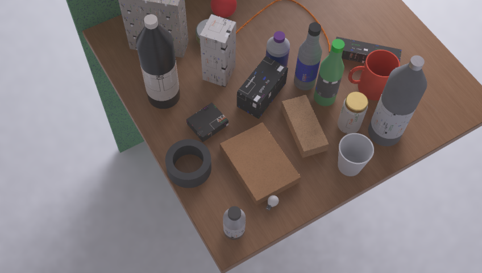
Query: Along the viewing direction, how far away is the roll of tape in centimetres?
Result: approx. 149 centimeters
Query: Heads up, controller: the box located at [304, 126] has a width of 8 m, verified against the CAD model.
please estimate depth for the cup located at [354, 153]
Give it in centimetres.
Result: approx. 150 centimeters
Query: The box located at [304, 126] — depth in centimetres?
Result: approx. 152 centimeters
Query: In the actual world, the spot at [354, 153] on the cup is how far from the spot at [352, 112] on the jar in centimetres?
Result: approx. 11 centimeters
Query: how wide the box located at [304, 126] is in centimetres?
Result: About 8 centimeters, going by the photo. Is 8 m a typo?
